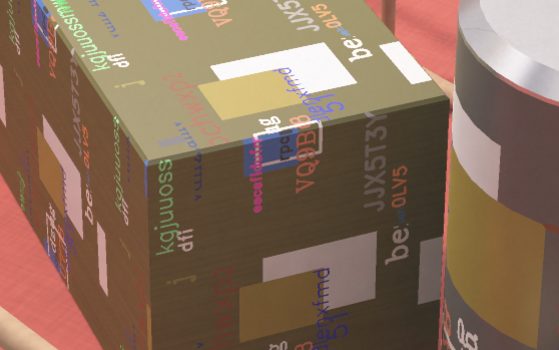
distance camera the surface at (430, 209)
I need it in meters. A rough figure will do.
~0.57 m
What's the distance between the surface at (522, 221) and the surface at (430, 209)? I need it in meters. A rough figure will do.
~0.06 m
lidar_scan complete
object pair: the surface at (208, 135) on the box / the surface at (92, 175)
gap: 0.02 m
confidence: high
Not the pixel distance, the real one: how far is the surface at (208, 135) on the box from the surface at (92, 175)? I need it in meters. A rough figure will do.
0.02 m
